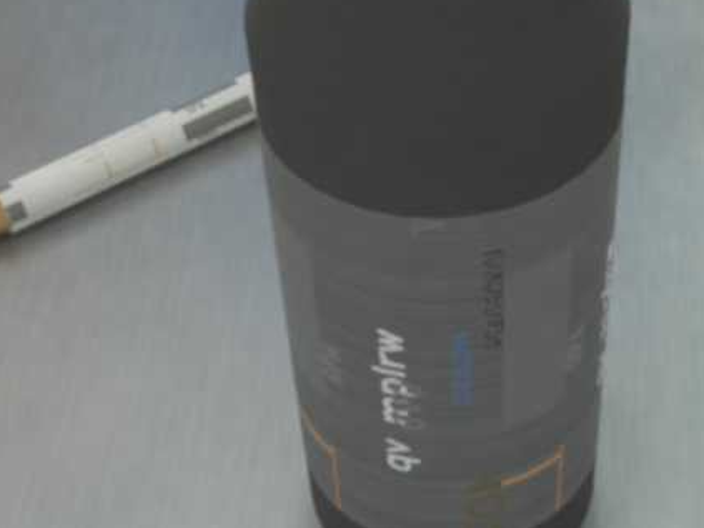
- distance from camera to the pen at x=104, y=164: 356 mm
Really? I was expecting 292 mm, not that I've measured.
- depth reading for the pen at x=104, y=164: 356 mm
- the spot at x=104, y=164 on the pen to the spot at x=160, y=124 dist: 16 mm
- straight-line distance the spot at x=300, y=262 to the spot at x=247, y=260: 109 mm
